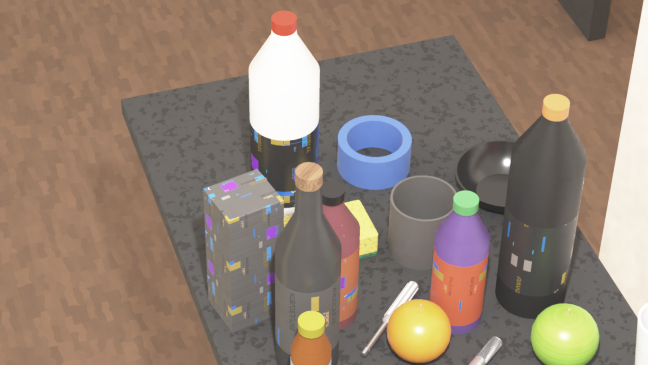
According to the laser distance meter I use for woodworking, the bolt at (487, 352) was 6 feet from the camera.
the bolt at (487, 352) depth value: 6 feet
